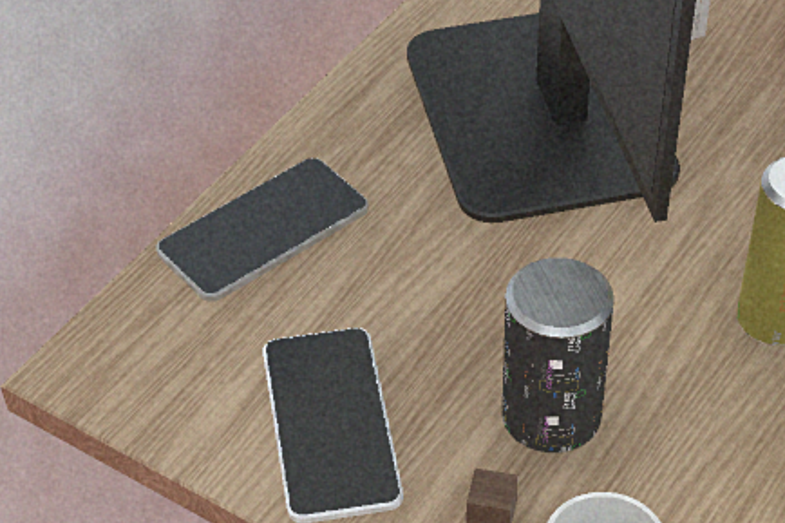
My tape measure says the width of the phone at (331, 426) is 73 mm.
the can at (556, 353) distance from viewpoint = 1020 mm
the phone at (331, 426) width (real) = 73 mm
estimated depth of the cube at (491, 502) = 1043 mm
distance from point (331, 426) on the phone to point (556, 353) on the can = 171 mm
